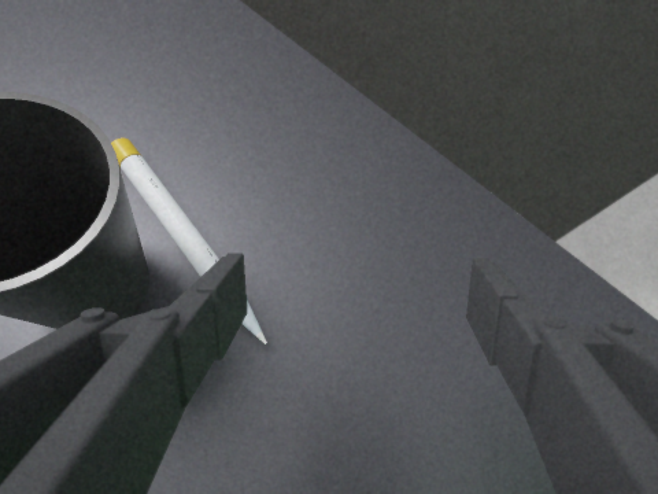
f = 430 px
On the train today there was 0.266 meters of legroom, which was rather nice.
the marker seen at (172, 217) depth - 0.239 meters
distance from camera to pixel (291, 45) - 0.322 meters
